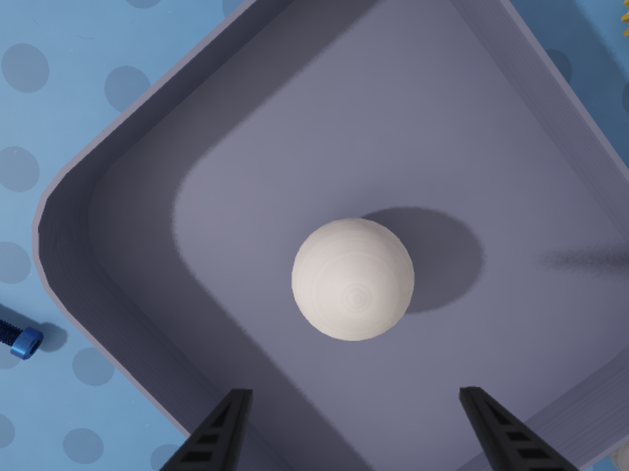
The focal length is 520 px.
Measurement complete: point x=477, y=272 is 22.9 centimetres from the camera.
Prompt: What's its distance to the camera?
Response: 22.9 centimetres

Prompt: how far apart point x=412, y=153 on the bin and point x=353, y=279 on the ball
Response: ~6.8 centimetres

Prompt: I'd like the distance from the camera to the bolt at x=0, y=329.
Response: ~23 centimetres

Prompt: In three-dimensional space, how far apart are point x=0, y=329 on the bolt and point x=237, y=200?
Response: ~11.8 centimetres

